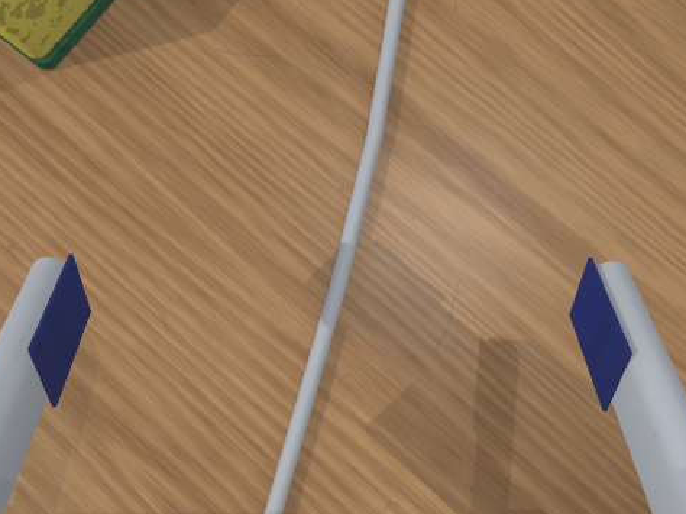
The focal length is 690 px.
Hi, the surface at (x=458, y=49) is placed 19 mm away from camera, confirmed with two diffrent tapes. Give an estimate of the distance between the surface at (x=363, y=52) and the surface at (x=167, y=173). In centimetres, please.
6.2 cm.

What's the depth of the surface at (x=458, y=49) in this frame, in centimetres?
19 mm can't be right. It looks like about 19 cm.

